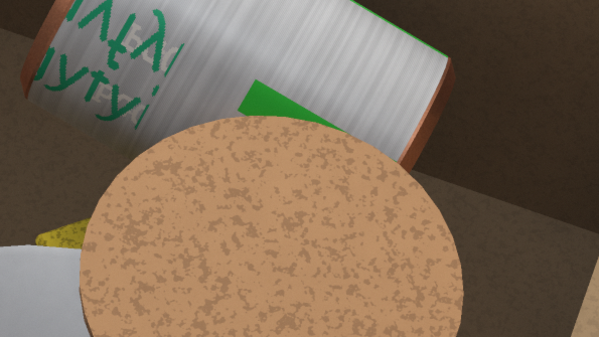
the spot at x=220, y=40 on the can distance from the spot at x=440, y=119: 134 mm.
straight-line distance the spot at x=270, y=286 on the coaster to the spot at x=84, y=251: 49 mm.
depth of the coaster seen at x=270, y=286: 533 mm.
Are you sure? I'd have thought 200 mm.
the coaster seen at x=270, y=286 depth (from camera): 533 mm.
